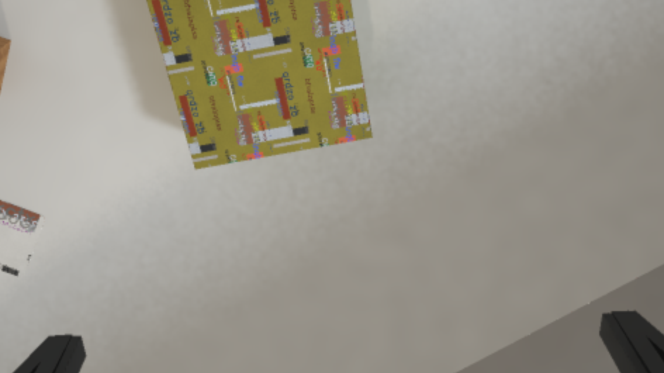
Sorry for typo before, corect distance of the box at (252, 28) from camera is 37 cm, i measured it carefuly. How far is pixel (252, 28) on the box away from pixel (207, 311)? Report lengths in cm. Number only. 23.1
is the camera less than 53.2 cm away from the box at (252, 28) yes
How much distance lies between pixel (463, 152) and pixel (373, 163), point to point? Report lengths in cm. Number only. 6
